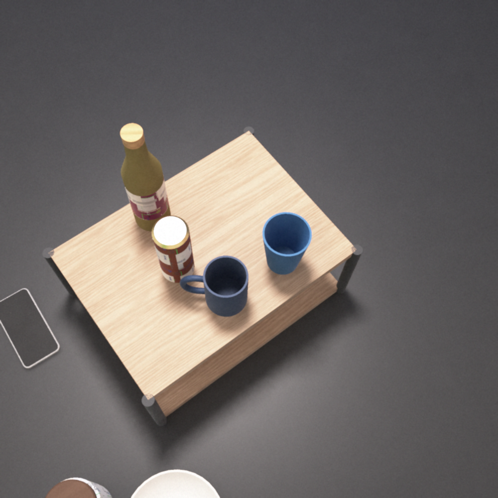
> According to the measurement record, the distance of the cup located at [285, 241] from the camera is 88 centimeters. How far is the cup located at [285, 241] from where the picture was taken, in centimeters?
88
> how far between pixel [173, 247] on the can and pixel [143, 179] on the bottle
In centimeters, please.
9.9
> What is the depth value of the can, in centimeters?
76.1
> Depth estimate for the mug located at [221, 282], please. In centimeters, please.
86.6
